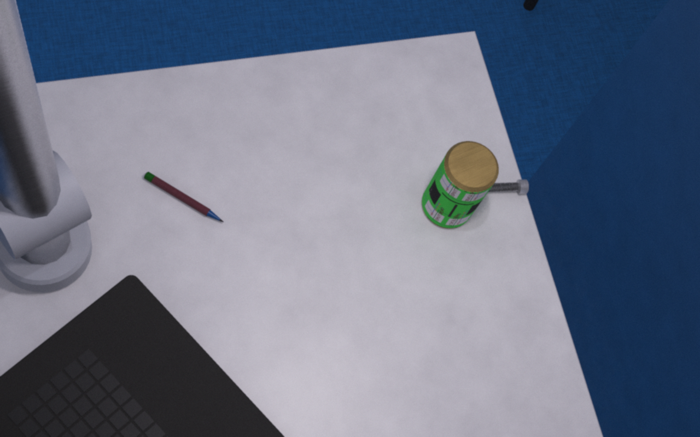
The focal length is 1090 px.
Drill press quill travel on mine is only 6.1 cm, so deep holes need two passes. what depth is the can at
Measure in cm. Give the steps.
True span ≈ 6.3 cm
Opposite edges: (437, 169), (481, 200)
Span in pixels = √((481 - 437)² + (200 - 169)²) = 54 px
Depth = focal length · true span / span in pixels = 1090 · 6.3 / 54 = 127.2 cm
